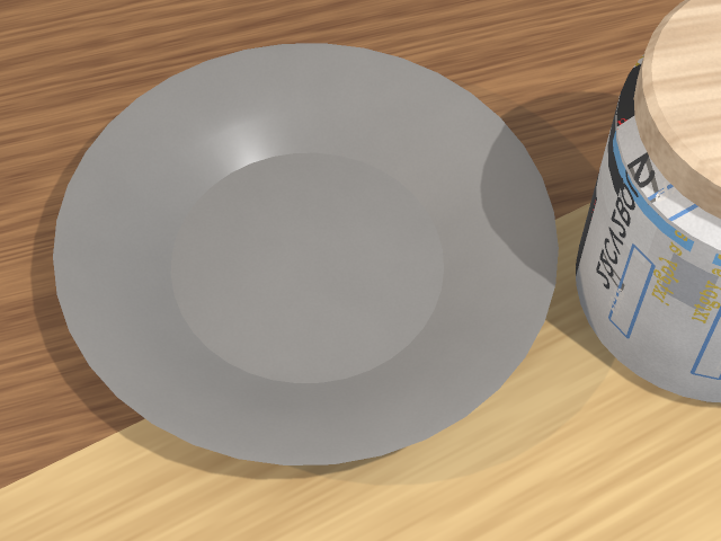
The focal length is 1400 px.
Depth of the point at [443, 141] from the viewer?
About 44 centimetres from the camera.

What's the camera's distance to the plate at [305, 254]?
42.7 centimetres, roughly.

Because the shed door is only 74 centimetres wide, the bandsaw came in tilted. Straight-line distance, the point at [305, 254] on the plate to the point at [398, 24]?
10.2 centimetres

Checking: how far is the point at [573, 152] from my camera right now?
Roughly 45.4 centimetres from the viewpoint.

